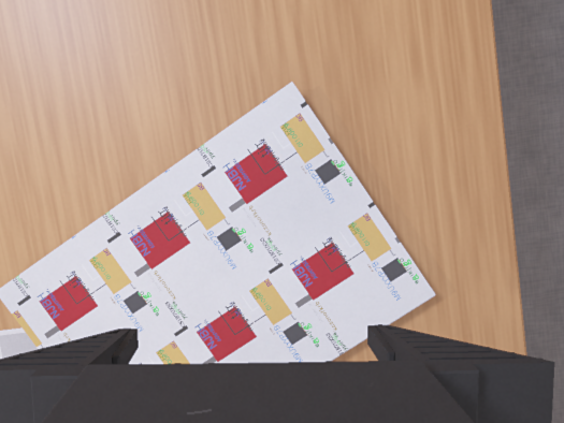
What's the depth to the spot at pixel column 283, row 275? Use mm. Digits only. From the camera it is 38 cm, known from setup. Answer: 380
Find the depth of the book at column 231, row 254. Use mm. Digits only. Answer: 377
